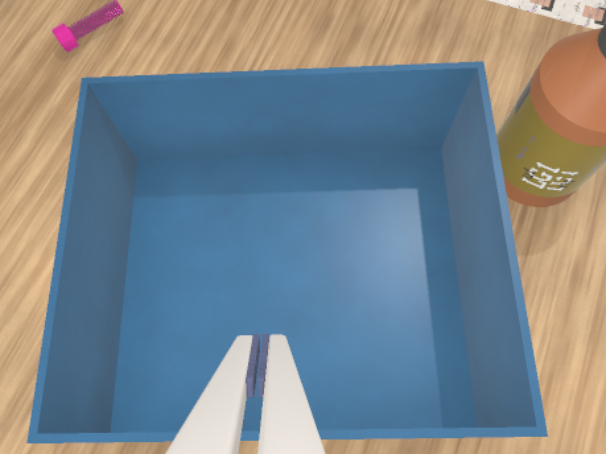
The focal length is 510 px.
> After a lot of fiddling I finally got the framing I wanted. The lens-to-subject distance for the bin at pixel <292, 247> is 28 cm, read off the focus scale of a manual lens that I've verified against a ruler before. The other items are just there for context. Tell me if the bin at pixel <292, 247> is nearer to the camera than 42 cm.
Yep.
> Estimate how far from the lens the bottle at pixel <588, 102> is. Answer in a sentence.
The depth of the bottle at pixel <588, 102> is 22 cm.
